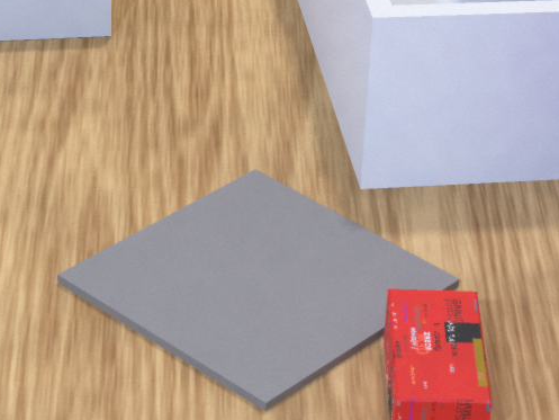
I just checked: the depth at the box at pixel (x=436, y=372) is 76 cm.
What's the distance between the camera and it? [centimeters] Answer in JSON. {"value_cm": 76}
